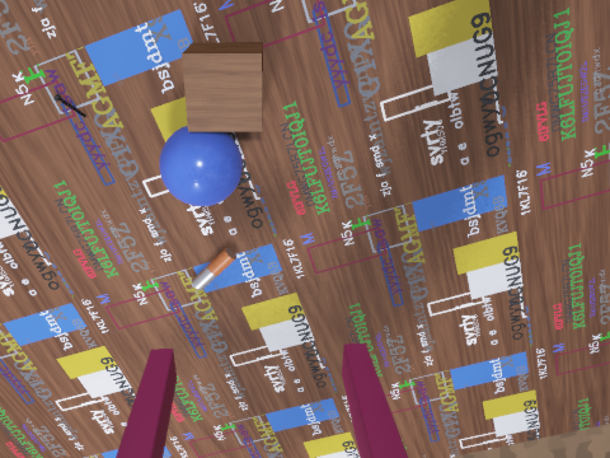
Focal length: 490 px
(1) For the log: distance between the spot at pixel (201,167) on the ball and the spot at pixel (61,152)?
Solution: ~14.6 cm
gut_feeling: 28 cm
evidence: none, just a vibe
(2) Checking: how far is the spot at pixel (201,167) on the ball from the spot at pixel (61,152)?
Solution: ~14.6 cm
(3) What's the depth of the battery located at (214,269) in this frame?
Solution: ~46.5 cm
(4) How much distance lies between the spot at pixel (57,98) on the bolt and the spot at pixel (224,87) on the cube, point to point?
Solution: ~15 cm
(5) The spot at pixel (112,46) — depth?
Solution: ~37.7 cm
